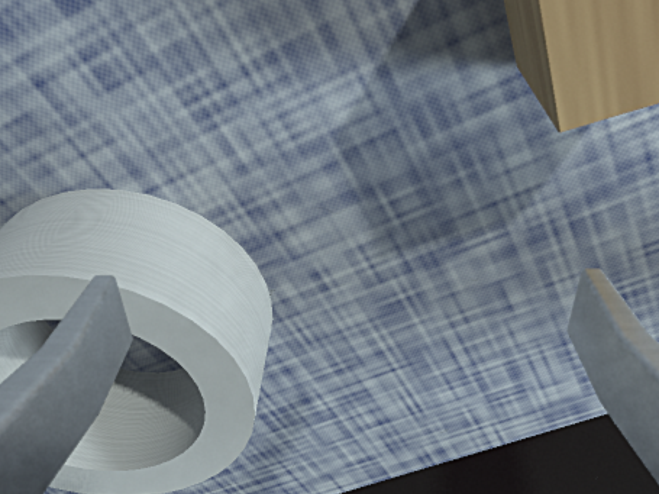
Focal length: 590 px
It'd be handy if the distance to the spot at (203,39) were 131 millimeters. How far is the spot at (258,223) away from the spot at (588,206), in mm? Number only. 120
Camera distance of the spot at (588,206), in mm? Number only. 207
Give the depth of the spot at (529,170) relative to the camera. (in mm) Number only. 200
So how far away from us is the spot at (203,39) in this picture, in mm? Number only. 180
